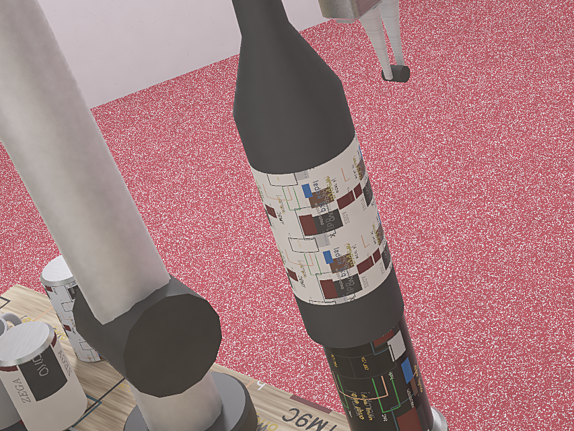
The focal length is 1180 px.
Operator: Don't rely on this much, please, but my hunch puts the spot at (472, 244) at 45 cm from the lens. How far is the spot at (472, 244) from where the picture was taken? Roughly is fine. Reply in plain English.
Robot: The spot at (472, 244) is at a depth of 283 cm.
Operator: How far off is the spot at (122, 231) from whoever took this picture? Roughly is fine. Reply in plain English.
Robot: The camera sees the spot at (122, 231) at a depth of 106 cm.
